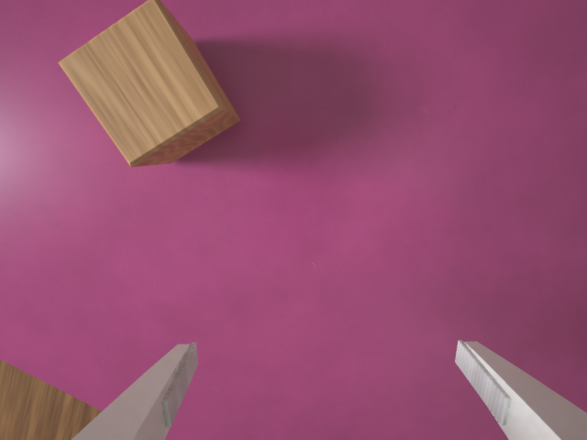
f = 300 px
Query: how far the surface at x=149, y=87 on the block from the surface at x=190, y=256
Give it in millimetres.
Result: 86 millimeters.
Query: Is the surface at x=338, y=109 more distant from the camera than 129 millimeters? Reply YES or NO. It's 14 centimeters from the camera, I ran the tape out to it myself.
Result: YES.
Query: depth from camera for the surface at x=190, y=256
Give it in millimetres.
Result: 155 millimeters.
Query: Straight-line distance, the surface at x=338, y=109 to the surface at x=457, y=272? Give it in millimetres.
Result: 106 millimeters.
